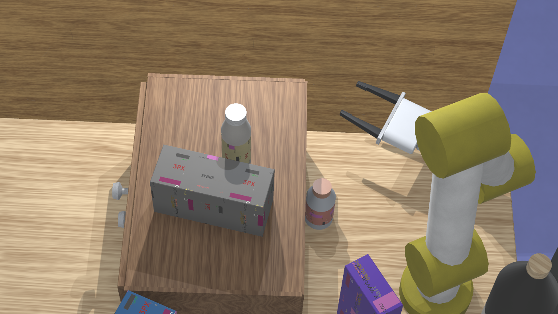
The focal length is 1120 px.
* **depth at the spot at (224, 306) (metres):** 1.6
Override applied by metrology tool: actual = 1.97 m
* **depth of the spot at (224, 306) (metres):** 1.97
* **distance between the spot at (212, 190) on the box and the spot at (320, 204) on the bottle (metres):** 0.33
